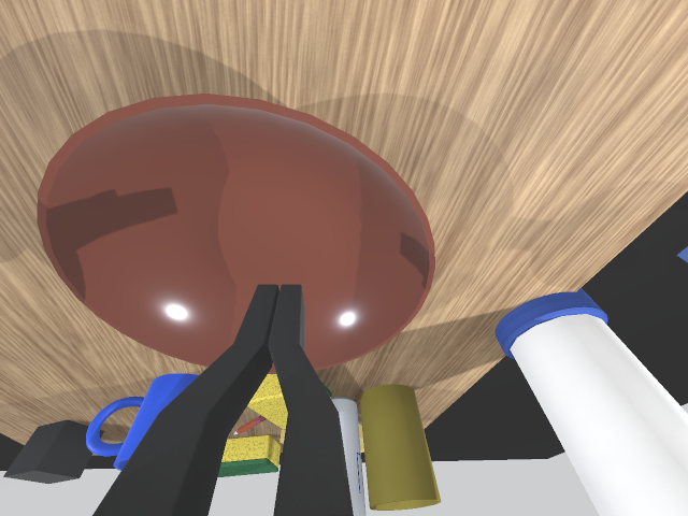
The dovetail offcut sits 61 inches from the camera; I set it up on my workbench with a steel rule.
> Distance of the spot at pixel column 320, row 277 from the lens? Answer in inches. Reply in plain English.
It's 8.1 inches away.
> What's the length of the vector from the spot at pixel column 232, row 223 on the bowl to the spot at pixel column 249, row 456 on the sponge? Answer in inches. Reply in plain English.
I'd say 16.8 inches.
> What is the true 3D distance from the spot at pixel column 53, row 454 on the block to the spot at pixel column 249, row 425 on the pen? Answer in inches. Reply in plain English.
About 9.2 inches apart.
